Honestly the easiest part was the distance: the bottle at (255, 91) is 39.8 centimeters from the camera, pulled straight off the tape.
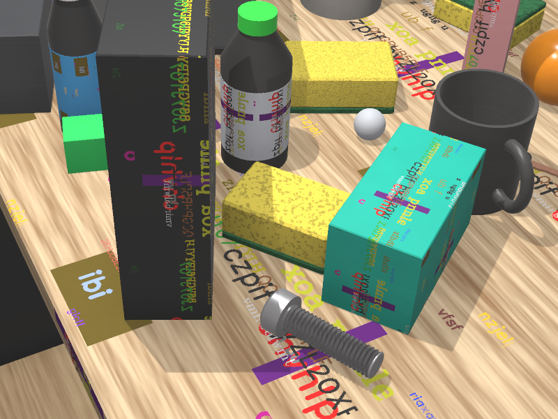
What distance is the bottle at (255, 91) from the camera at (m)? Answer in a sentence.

In camera coordinates, the bottle at (255, 91) has a depth of 0.398 meters.

